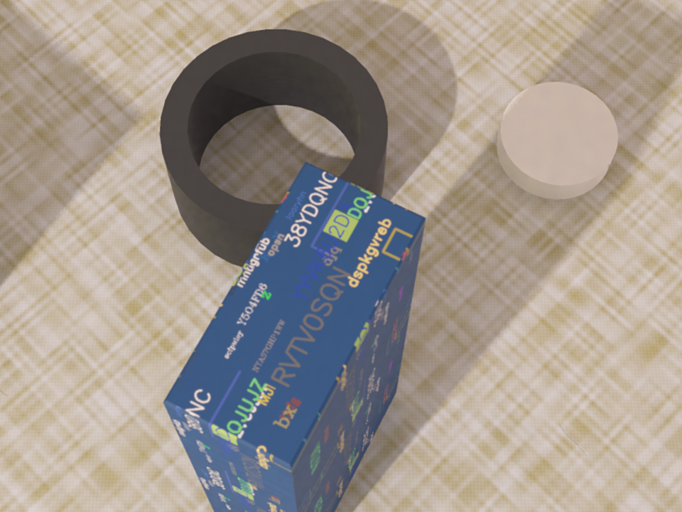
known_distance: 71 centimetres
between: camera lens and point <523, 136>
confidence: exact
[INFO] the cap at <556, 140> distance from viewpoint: 70.9 centimetres
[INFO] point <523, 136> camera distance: 71 centimetres
